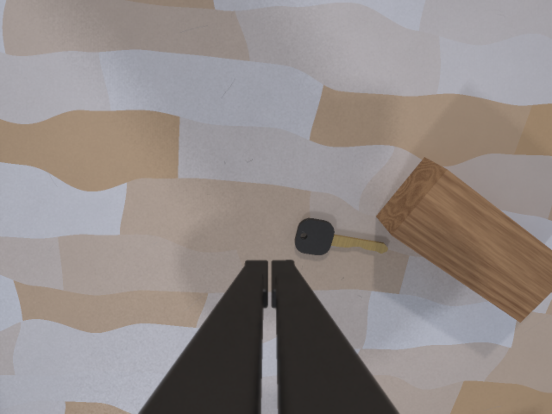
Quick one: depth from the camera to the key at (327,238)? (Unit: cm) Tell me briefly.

22.2 centimetres, roughly.

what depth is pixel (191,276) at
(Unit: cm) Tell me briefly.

Approximately 22.7 centimetres.

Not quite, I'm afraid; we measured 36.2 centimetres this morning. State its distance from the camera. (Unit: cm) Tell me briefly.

Using the given value, 36.2 centimetres.

